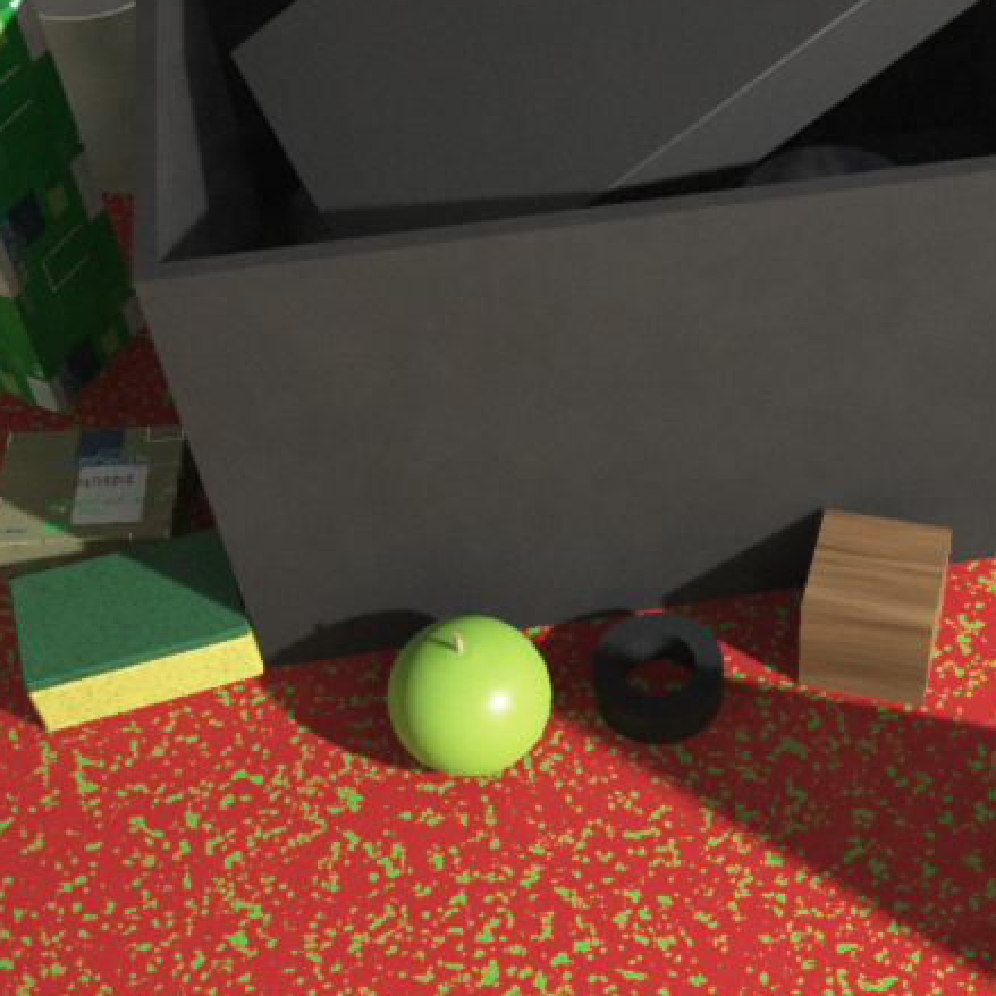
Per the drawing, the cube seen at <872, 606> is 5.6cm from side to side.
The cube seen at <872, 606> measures 5.6cm across.
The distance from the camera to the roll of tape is 78.8cm.
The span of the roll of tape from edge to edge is 5.5cm.
